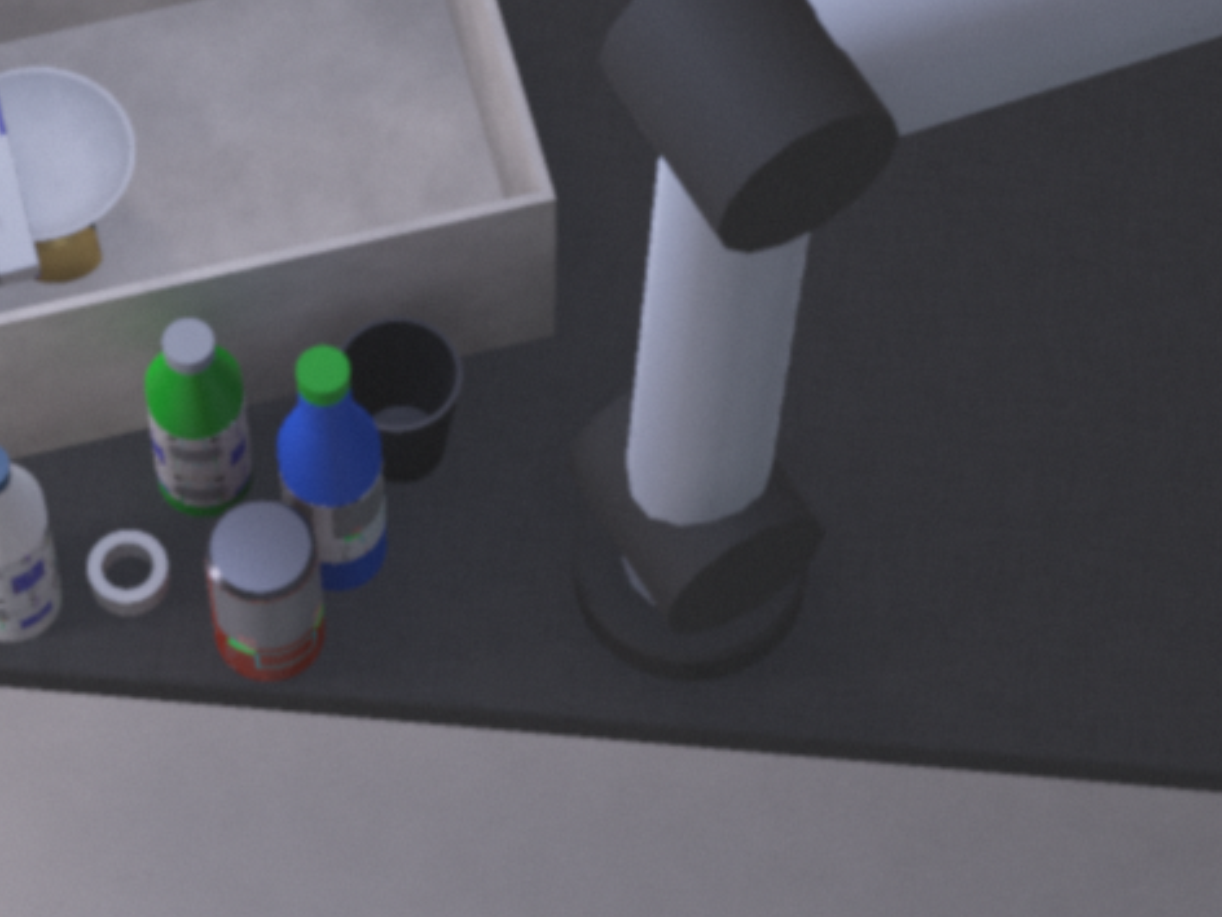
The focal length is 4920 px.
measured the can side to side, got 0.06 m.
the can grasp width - 0.06 m
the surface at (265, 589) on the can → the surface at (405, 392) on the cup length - 0.21 m
